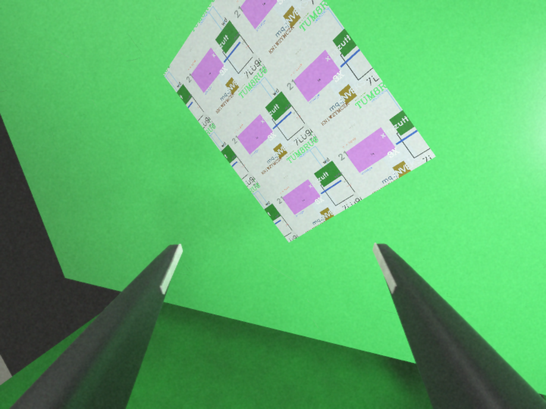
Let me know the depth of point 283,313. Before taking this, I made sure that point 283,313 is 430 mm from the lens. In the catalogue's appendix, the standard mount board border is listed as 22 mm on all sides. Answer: 430 mm
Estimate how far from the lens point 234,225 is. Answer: 409 mm
